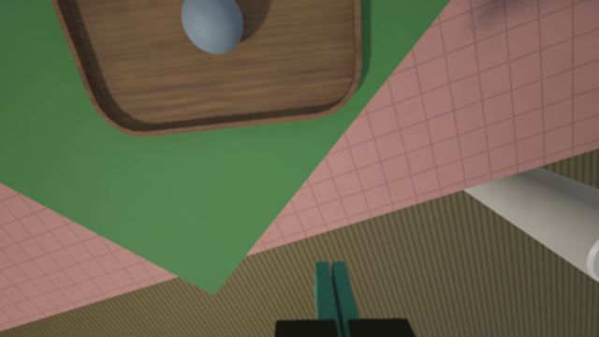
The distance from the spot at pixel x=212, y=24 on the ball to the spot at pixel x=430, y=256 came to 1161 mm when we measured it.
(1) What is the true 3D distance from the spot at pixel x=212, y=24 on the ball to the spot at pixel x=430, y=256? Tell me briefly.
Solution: 1161 mm, going by the figure you gave.
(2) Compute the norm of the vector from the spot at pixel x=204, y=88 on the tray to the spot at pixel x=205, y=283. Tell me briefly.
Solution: Straight line: 230 mm.
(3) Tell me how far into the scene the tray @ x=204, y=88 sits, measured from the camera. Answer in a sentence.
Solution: It's 214 mm away.
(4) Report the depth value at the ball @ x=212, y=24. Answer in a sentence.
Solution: The camera is 160 mm from the ball @ x=212, y=24.
